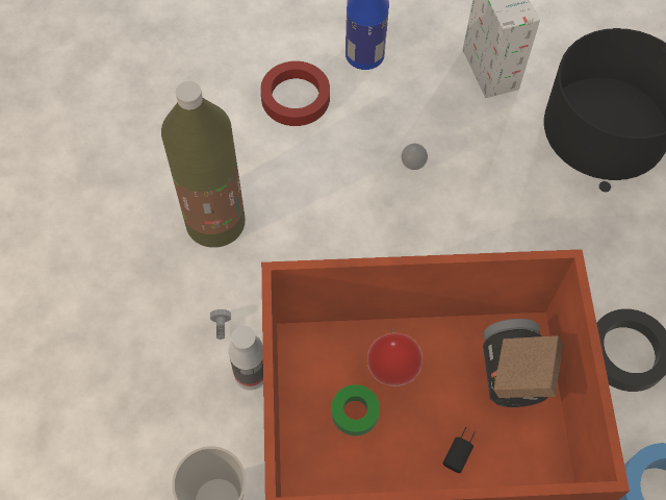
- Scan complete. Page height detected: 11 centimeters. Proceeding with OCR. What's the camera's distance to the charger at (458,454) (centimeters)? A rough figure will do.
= 119
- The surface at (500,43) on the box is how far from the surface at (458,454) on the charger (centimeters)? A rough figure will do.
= 59
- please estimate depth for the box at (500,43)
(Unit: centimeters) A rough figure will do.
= 136
